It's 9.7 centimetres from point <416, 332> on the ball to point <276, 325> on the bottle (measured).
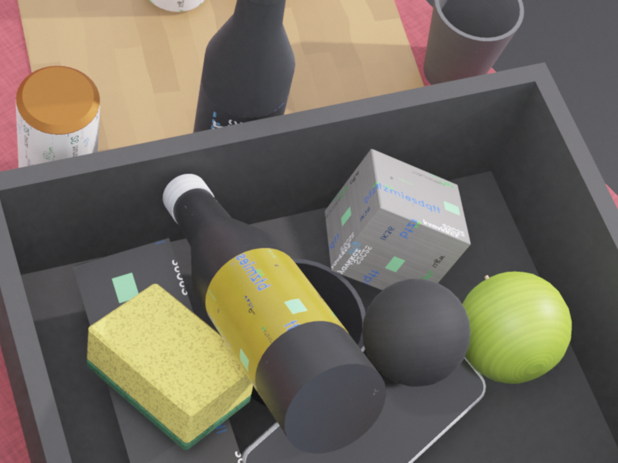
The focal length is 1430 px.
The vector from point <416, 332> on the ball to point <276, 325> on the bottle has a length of 9.7 centimetres.
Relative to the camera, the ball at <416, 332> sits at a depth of 74.7 centimetres.
